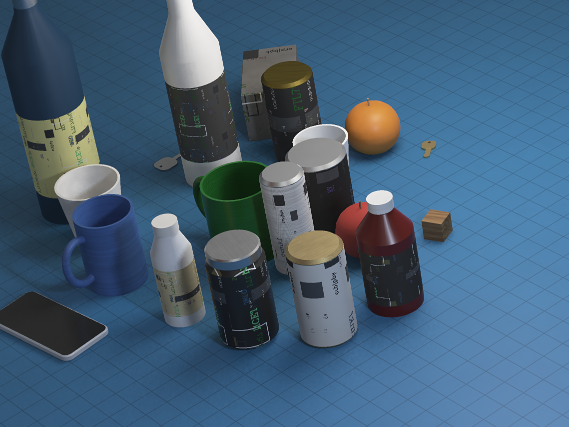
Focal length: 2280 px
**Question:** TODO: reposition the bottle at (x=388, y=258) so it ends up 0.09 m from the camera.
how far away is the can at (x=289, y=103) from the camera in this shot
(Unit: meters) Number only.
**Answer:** 2.86

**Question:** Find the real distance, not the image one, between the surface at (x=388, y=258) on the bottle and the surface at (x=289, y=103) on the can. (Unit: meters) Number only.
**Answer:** 0.37

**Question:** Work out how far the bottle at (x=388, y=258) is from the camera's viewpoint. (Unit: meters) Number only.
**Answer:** 2.57

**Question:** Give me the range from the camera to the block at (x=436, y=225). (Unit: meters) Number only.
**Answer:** 2.71

